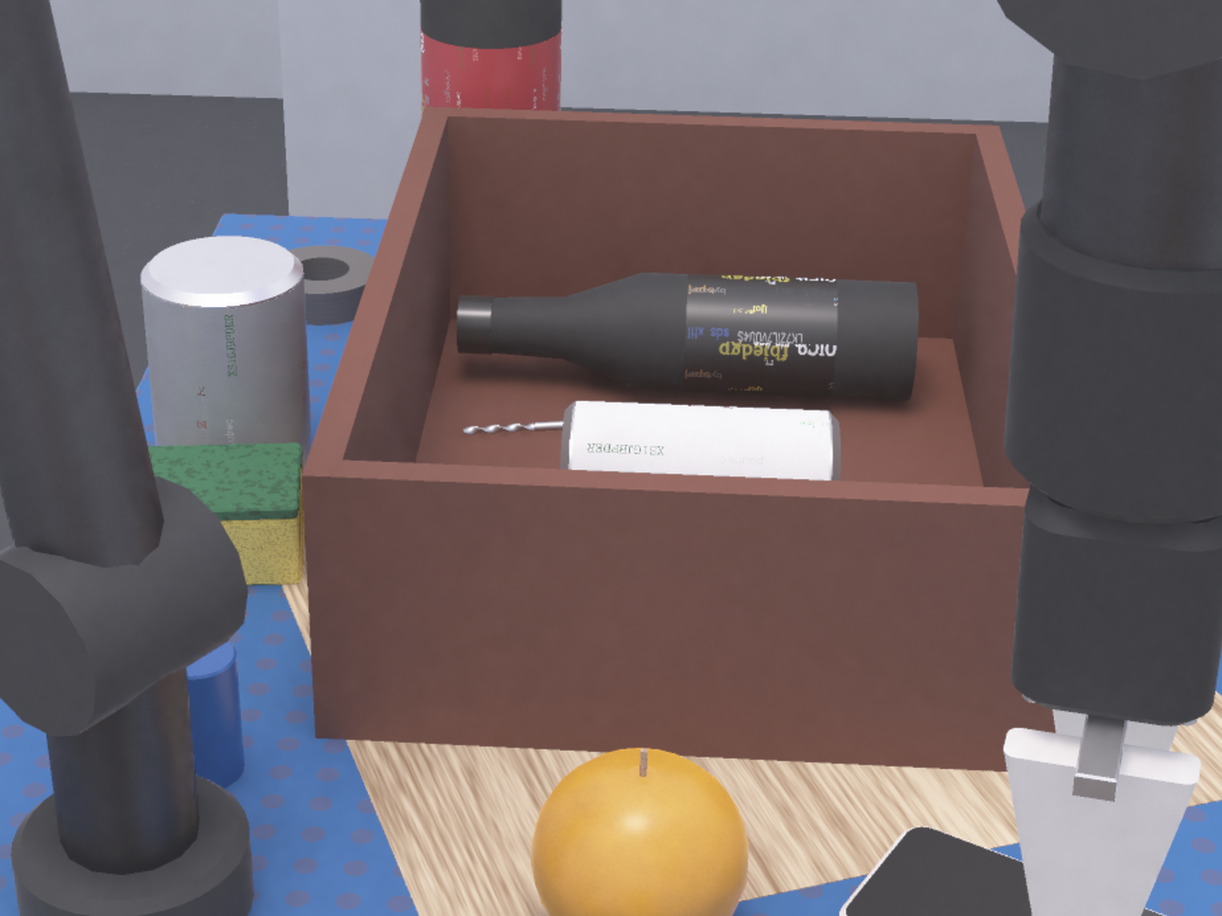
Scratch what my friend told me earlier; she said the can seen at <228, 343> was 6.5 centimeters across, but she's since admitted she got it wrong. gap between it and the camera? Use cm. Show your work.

True span ≈ 7.2 cm
Opposite edges: (148, 357), (306, 349)
Apparent span = √((306 − 148)² + (357 − 349)²) = 158 px
Focal length ≈ 2210 px
Distance from the camera = focal length × true span / apparent span = 2210 × 7.2 / 158 = 100.7 cm
